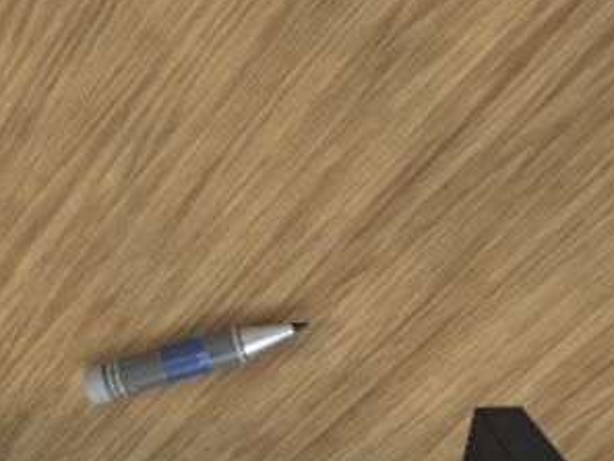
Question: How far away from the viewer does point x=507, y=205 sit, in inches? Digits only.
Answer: 14.4

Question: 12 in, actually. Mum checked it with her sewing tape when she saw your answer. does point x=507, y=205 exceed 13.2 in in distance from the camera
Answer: No

